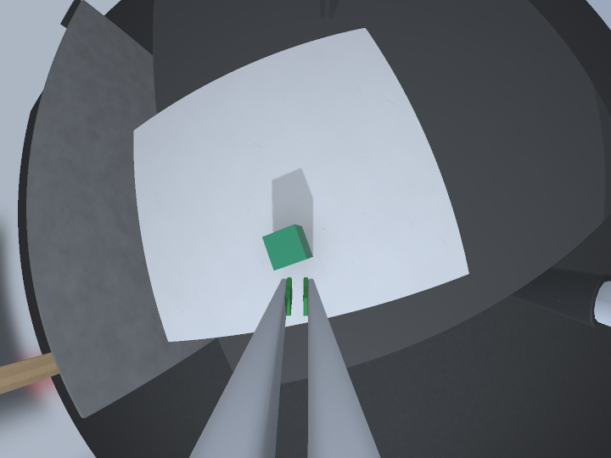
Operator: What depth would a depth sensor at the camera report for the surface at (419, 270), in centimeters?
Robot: about 26.5cm
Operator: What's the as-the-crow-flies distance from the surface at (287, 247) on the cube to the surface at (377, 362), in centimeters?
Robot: about 105.7cm
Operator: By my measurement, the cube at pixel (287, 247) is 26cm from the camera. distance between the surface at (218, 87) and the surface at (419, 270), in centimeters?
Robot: about 39.1cm
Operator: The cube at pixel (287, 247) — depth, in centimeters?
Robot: 26cm
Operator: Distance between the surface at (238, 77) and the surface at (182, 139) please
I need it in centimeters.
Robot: about 13.1cm
